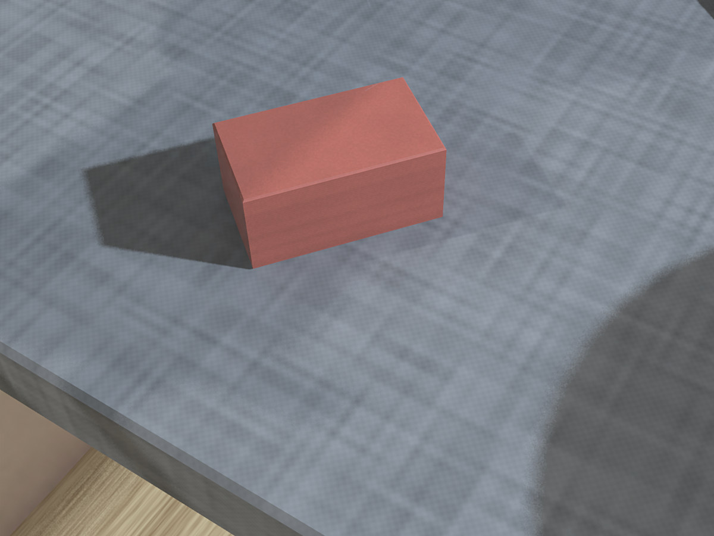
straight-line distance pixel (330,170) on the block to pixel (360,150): 1.1 centimeters
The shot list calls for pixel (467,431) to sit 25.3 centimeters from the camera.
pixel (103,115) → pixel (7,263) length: 6.5 centimeters
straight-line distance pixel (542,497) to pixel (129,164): 16.2 centimeters
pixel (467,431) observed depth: 25 centimeters
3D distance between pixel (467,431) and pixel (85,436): 10.6 centimeters
